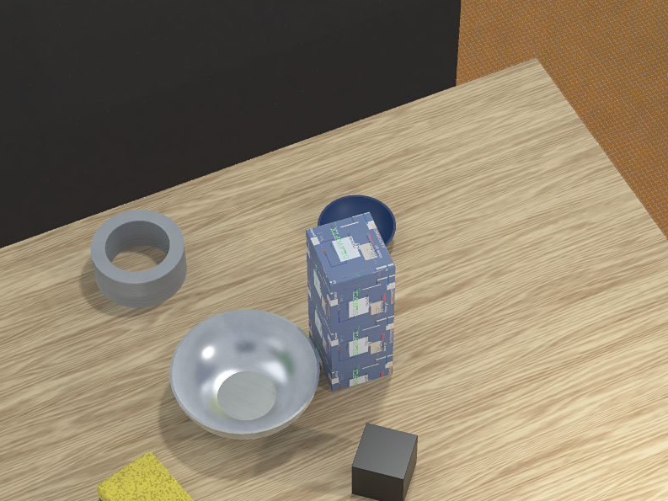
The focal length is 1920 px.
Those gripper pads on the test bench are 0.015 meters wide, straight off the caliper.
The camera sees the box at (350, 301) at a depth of 2.05 meters.
